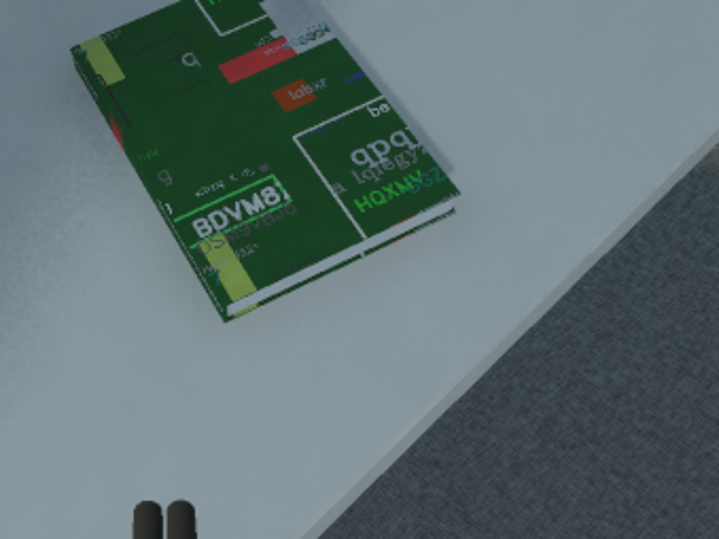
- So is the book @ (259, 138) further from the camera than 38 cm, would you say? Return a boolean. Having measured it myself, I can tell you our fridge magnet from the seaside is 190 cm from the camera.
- true
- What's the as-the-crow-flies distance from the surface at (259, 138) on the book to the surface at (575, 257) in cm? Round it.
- 15 cm
